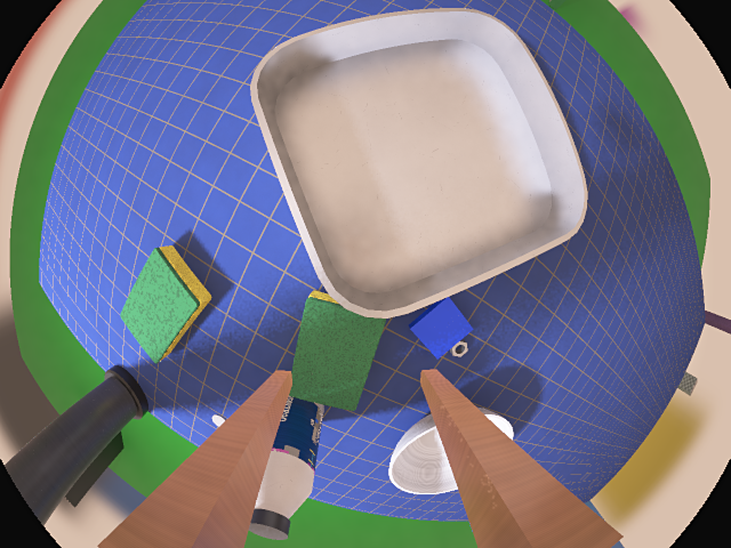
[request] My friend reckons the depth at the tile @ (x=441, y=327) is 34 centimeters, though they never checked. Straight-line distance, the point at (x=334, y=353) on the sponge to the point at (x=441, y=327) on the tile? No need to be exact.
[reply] 10 centimeters.
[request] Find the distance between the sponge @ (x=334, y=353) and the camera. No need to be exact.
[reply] 21 centimeters.
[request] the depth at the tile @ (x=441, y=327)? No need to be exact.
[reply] 23 centimeters.
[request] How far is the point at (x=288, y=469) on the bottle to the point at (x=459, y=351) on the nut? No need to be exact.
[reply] 19 centimeters.
